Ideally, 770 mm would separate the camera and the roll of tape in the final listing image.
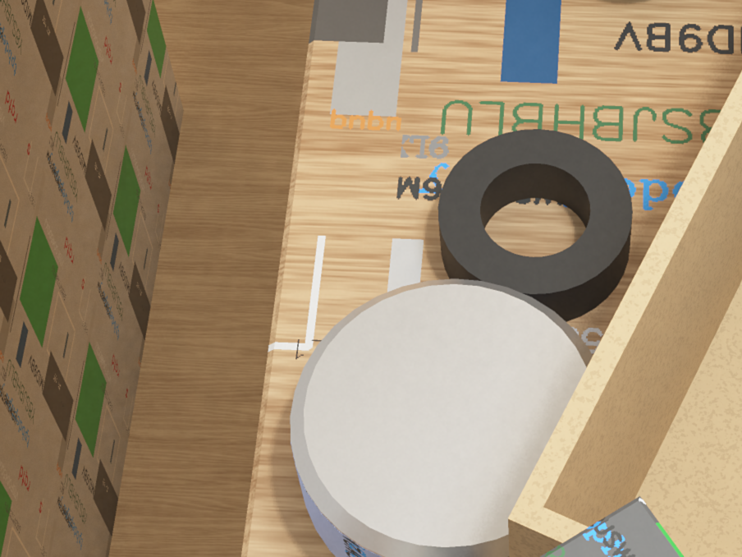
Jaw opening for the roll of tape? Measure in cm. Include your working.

Depth: about 56.6 cm
Edge pixels: (444, 182), (629, 250)
Apparent size = sqrt((629 - 444)^2 + (250 - 182)^2) = 197 px
Focal length: about 1960 px
True size = depth * apparent size / focal length = 56.6 * 197 / 1960 = 5.7 cm
